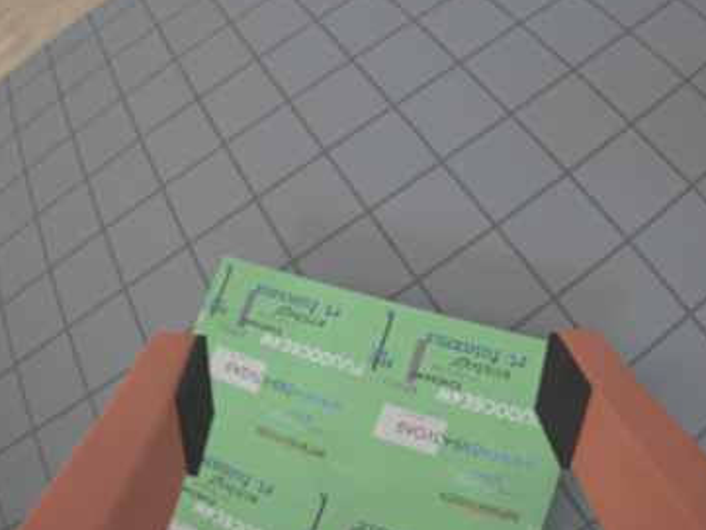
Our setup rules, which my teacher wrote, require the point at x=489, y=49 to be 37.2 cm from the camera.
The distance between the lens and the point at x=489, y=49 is 27.5 cm.
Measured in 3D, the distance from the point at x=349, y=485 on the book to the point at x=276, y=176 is 15 cm.
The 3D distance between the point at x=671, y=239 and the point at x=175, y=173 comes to 23.6 cm.
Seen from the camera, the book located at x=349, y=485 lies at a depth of 18.8 cm.
